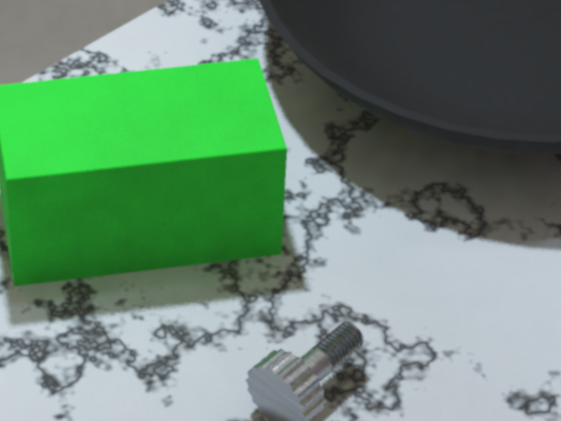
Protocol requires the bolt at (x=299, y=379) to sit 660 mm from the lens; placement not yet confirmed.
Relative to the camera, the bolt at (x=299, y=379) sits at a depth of 471 mm.
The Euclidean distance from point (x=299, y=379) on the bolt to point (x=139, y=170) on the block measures 69 mm.
